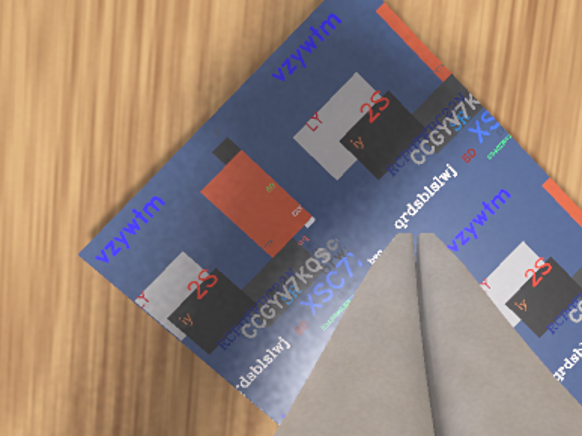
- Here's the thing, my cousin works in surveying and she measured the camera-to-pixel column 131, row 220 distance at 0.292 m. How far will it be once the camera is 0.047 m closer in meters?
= 0.245
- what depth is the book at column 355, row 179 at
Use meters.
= 0.284
